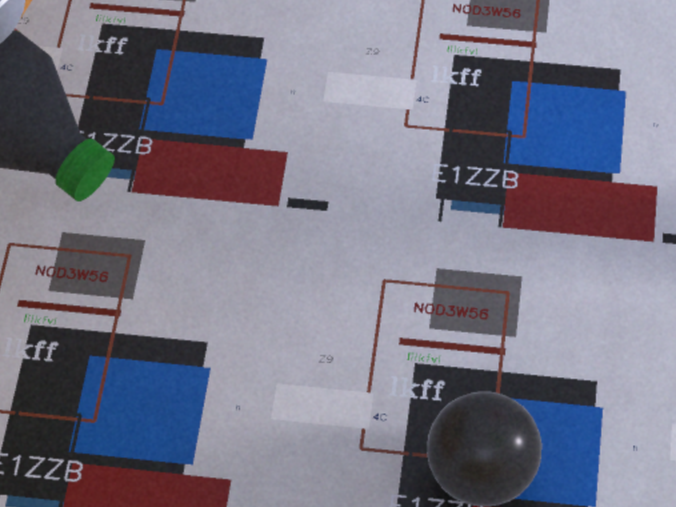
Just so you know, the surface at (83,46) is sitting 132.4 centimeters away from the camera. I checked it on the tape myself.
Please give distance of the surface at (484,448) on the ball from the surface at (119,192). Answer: 28.9 centimeters
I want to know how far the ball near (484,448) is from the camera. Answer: 110.6 centimeters
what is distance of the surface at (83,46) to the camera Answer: 132.4 centimeters
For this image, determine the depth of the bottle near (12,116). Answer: 97.6 centimeters
